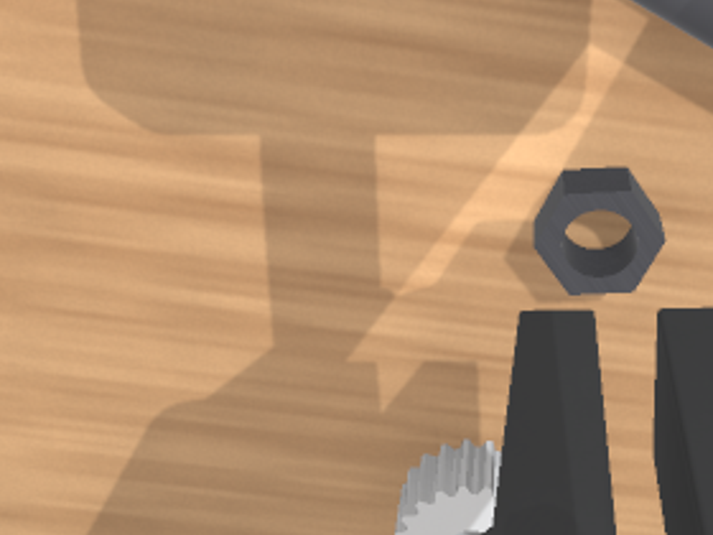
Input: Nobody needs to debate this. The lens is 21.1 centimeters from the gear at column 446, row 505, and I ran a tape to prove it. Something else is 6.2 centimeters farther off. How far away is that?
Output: 27.3 centimeters
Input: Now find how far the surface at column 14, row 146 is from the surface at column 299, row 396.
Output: ~6.8 centimeters
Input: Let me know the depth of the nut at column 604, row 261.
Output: ~19.2 centimeters
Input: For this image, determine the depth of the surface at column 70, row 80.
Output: ~19.5 centimeters
